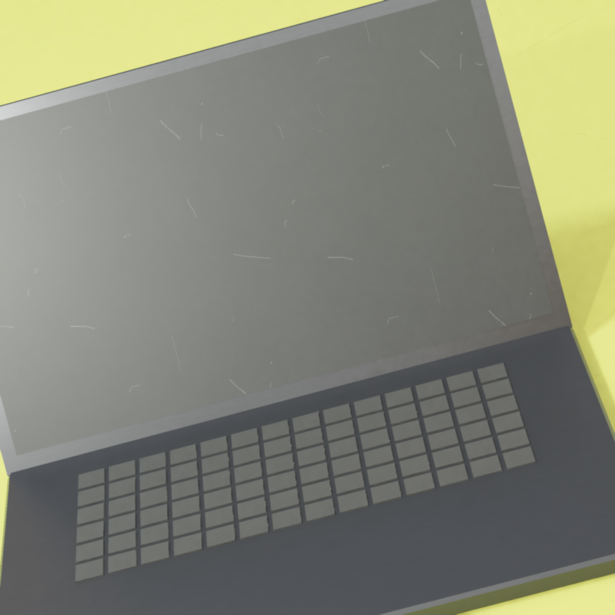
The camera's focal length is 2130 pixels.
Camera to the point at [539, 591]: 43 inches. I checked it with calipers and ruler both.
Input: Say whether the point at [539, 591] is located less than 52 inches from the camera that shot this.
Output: yes
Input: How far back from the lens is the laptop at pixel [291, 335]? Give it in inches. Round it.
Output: It's 51 inches away.
